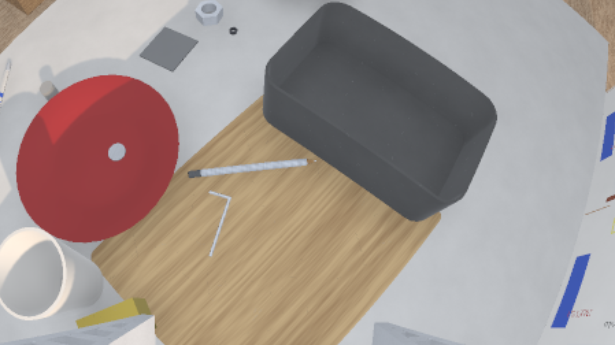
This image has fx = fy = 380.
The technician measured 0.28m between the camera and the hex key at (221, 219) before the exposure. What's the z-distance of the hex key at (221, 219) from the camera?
The depth is 0.28m.
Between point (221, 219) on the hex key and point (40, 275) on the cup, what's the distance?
It comes to 0.145m.
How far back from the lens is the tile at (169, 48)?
The depth is 0.327m.
